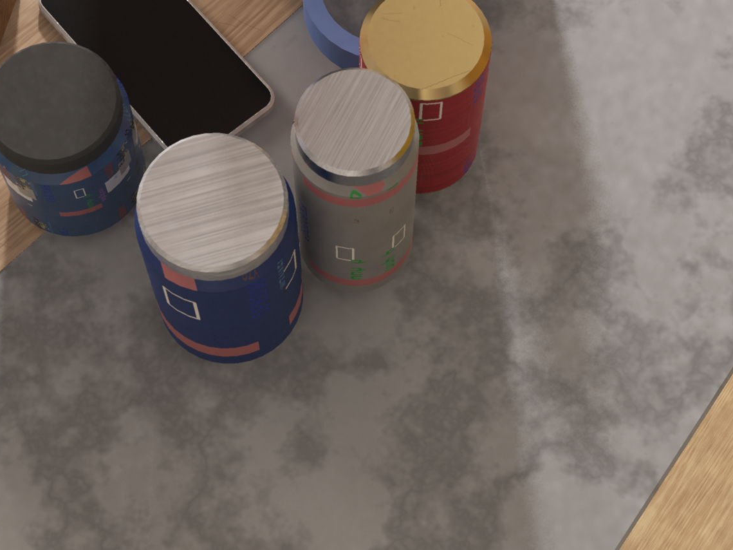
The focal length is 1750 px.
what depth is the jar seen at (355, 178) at Maybe 81 cm.
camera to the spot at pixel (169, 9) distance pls Estimated at 101 cm.
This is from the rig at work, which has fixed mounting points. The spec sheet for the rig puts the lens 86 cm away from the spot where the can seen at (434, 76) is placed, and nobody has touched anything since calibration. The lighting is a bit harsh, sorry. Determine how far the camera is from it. From what you told me, 86 cm.
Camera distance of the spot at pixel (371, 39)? 87 cm from the camera.
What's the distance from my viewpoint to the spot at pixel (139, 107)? 98 cm from the camera.
